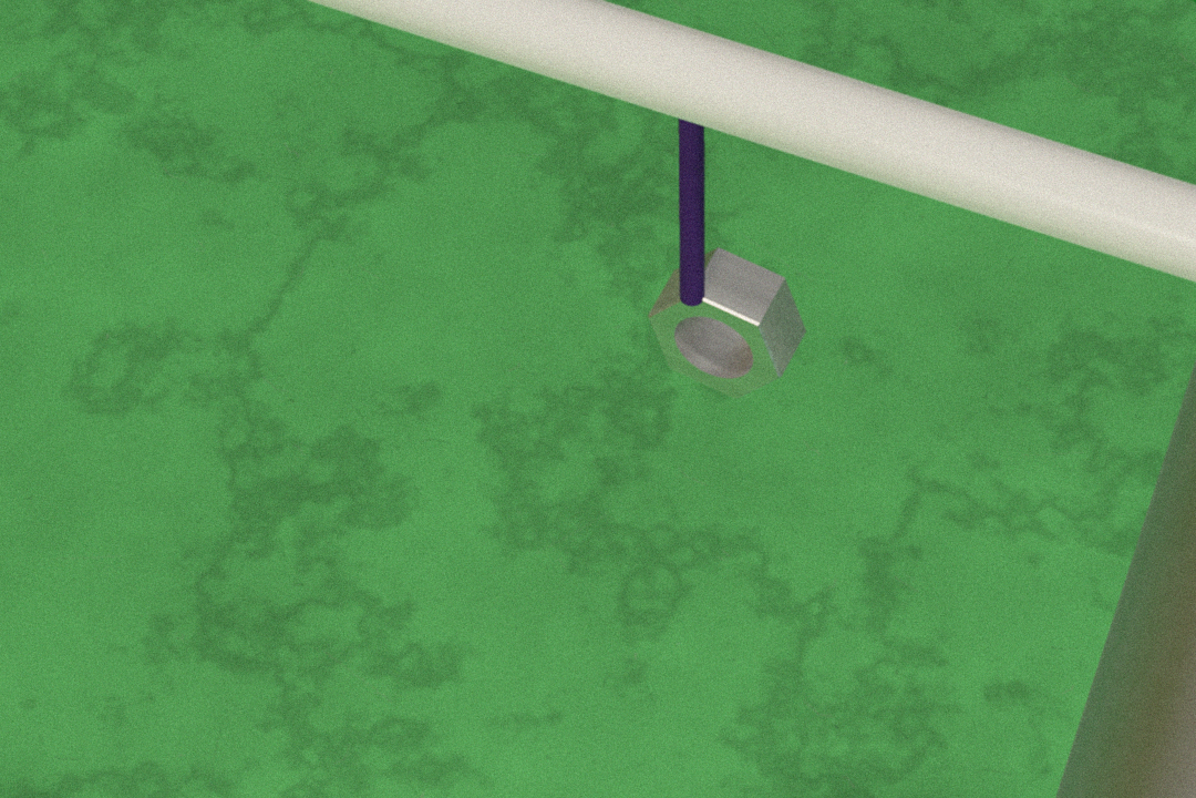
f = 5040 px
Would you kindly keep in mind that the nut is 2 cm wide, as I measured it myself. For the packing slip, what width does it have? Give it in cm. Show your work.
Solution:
Physical size: about 2.0 cm, as given
No estimate is needed, so the answer is 2.0 cm.
